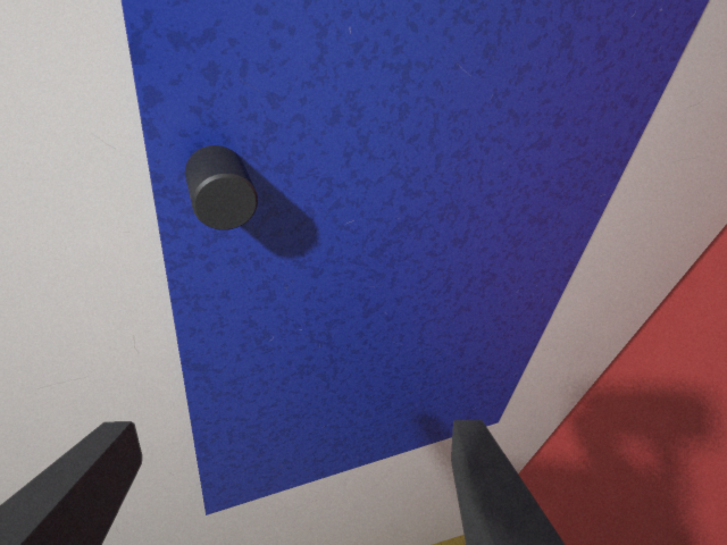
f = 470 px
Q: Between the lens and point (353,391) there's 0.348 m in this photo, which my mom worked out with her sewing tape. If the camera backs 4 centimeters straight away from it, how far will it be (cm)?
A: 38.8
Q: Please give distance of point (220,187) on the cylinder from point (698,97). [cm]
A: 30.4
